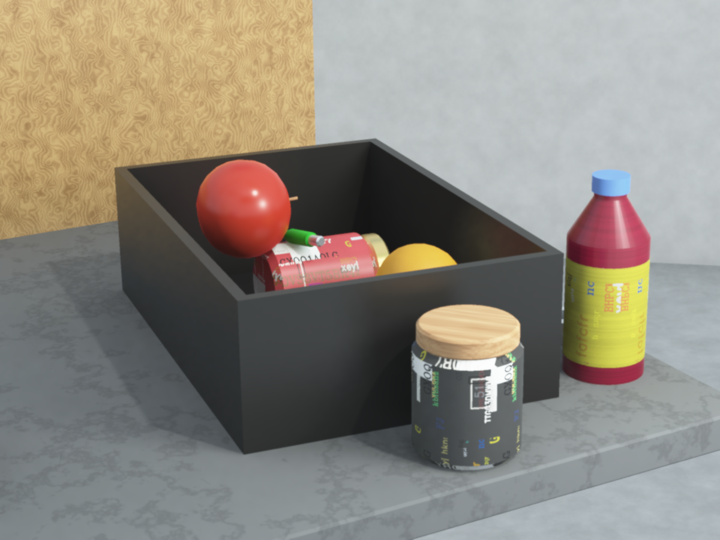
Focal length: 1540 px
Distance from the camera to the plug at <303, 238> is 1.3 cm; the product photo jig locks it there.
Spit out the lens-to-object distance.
It looks closer to 1.308 m, so I'd double-check that 1.3 cm.
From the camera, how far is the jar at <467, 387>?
~1.068 m
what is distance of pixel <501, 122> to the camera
~3.725 m
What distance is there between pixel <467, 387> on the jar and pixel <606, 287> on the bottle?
~0.195 m
